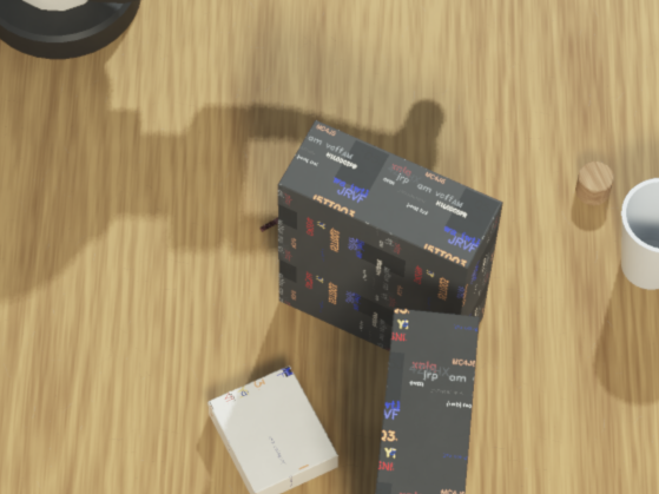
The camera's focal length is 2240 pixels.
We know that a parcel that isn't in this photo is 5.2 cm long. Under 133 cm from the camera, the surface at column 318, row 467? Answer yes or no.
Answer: No.
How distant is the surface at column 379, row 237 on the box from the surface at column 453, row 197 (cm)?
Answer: Straight line: 6 cm.
